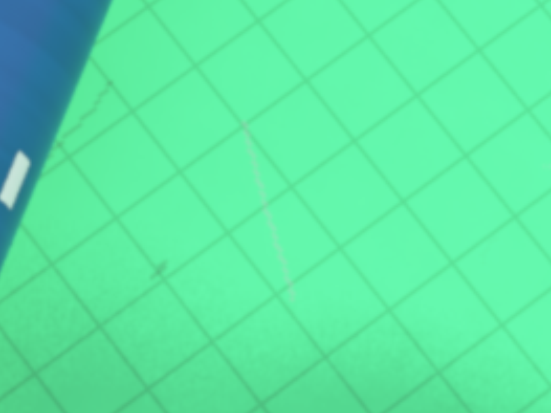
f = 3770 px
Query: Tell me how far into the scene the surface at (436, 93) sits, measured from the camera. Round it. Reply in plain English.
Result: Roughly 41 centimetres.
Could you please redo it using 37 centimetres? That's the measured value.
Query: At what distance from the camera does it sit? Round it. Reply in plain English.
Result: The stated value is 37 centimetres.
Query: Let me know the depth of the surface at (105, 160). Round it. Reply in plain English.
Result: It's 37 centimetres away.
